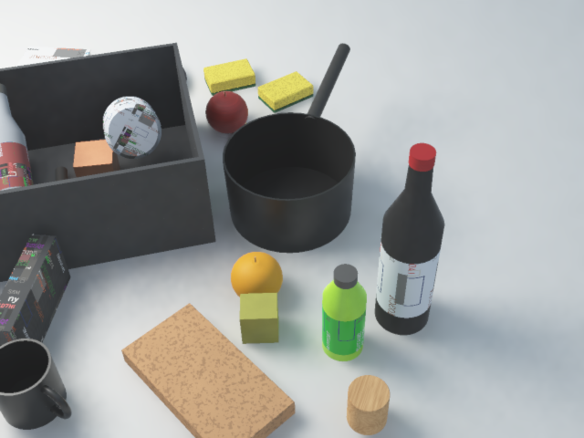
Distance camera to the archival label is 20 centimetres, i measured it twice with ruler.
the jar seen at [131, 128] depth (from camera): 118 centimetres
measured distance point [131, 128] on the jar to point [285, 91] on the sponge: 34 centimetres
